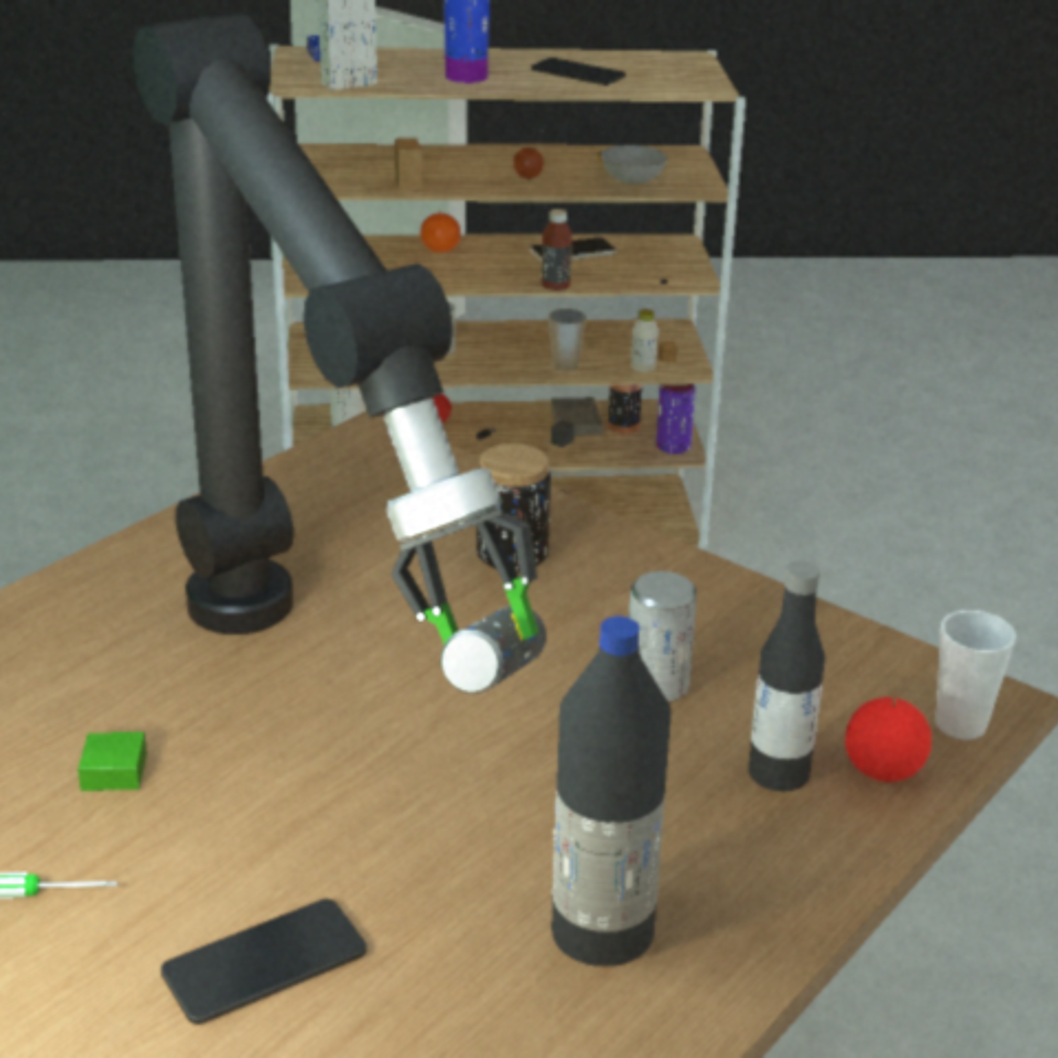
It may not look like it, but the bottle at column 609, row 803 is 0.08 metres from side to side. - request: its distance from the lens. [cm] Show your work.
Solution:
Physical size = 8.0 cm (your figure)
Endpoints: (556, 787), (664, 796)
Apparent size = √((664 - 556)² + (796 - 787)²) = 108 px
Focal length ≈ 1730 px
Distance = focal length · physical size / apparent size = 1730 · 8.0 / 108 = 128.1 cm
